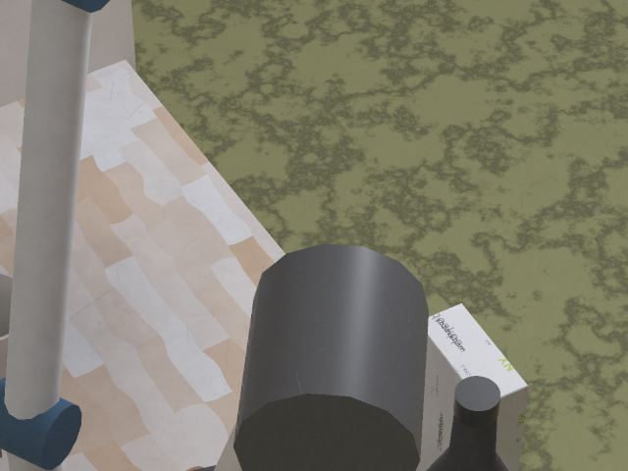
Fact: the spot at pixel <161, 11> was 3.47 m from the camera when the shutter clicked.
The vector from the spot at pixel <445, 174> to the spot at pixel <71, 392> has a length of 1.52 m.
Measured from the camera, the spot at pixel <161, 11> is 3.47 m away.
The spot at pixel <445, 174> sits 3.2 m from the camera.
